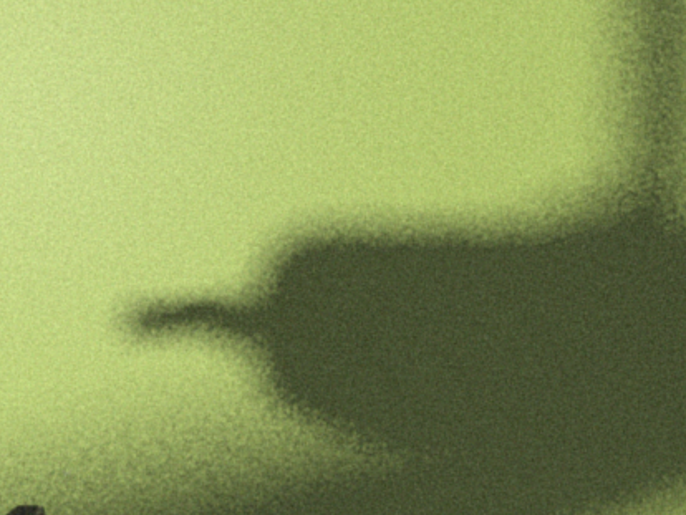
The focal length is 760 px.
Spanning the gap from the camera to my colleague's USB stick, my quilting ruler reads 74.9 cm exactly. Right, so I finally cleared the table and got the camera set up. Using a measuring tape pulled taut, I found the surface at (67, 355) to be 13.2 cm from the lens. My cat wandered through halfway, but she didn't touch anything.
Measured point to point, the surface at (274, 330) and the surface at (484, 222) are 4.2 cm apart.
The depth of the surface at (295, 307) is 13.4 cm.
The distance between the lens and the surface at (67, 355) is 13.2 cm.
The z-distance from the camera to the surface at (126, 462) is 14.1 cm.
